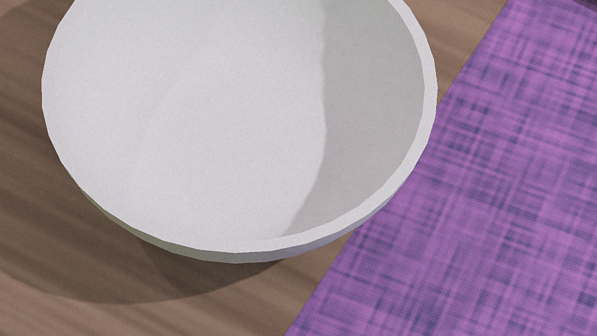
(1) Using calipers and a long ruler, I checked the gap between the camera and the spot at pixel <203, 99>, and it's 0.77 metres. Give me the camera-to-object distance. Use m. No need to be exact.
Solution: 0.77 metres
